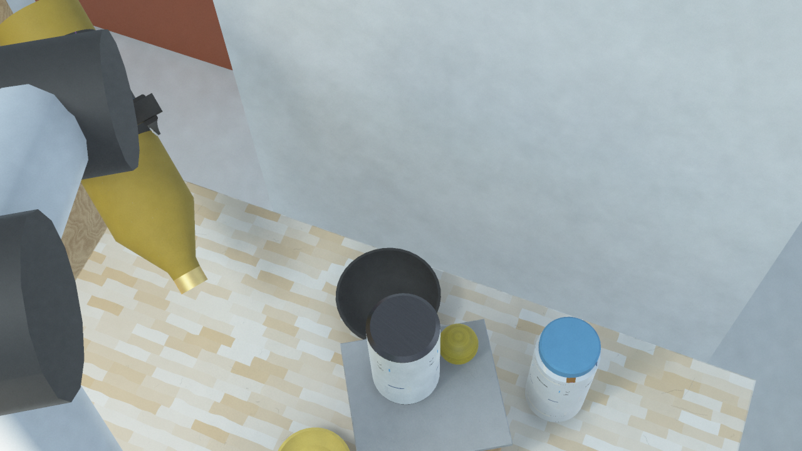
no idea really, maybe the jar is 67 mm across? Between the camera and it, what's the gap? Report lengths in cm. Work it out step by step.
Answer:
Physical size ≈ 6.0 cm
Edge pixels: (532, 359), (592, 379)
Apparent size = √((592 − 532)² + (379 − 359)²) = 63 px
Focal length ≈ 1020 px
Depth = focal length × physical size ÷ apparent size = 1020 × 6.0 ÷ 63 = 97.1 cm
